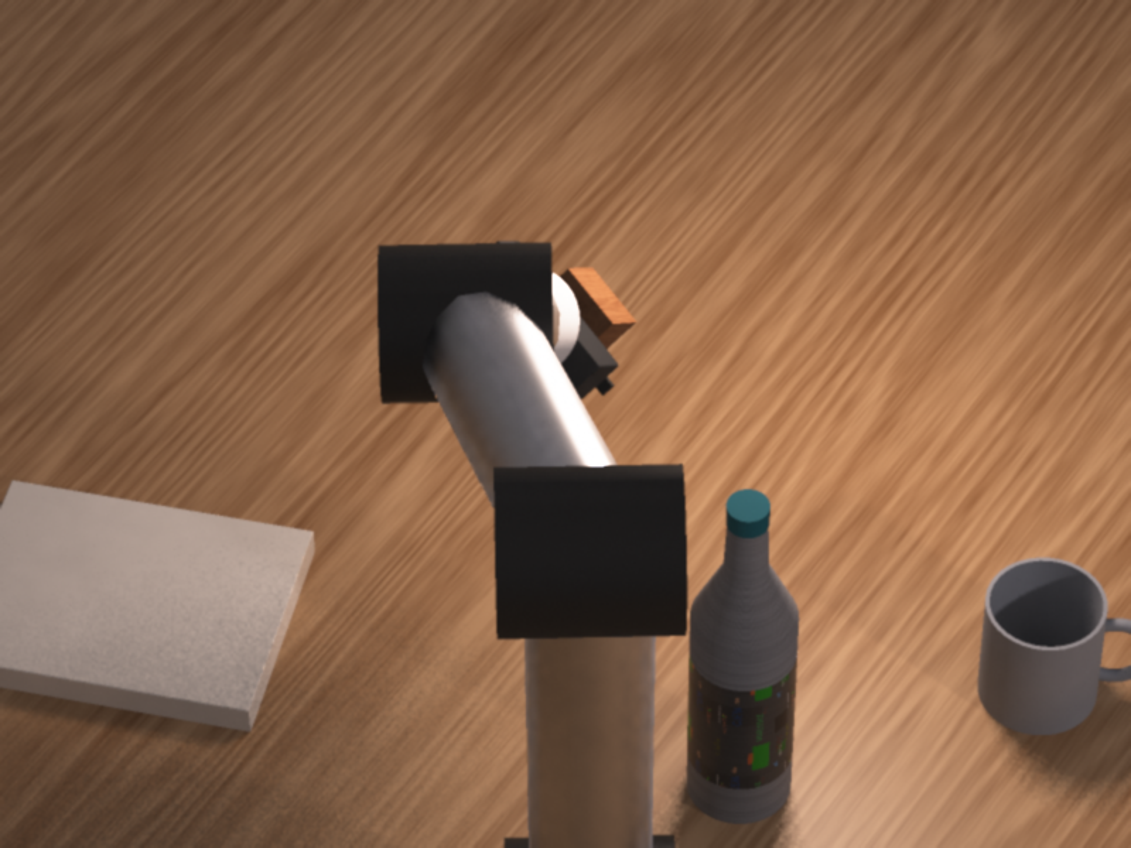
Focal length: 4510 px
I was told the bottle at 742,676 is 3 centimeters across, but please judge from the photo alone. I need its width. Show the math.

Distance from the camera: about 314.0 cm
Opposite edges: (688, 654), (796, 658)
Span in pixels = sqrt((796 - 688)^2 + (658 - 654)^2) = 108 px
Physical span = distance from the camera * span in pixels / focal length = 314.0 * 108 / 4510 = 7.5 cm
